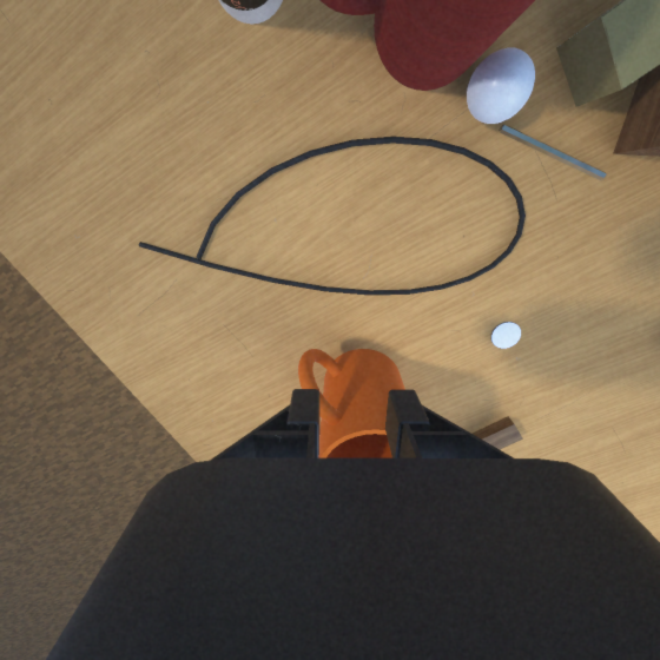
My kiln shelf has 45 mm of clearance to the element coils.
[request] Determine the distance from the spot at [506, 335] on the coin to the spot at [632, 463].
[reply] That's roughly 207 mm.
